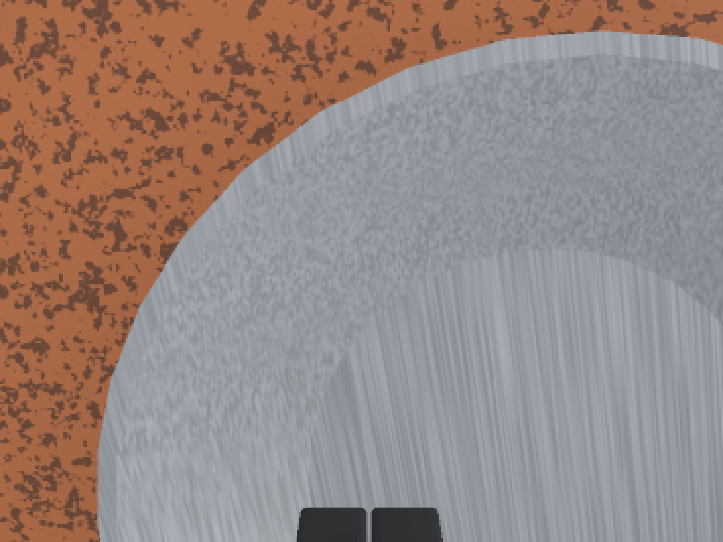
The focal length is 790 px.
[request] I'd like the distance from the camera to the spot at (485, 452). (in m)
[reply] In camera coordinates, the spot at (485, 452) has a depth of 0.143 metres.
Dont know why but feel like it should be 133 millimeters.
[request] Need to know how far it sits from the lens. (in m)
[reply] The camera sees the spot at (485, 452) at a depth of 0.143 metres.
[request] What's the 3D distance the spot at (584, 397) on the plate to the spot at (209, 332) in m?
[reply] The distance from the spot at (584, 397) on the plate to the spot at (209, 332) is 0.067 metres.
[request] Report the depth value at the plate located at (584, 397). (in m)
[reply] The depth at the plate located at (584, 397) is 0.141 metres.
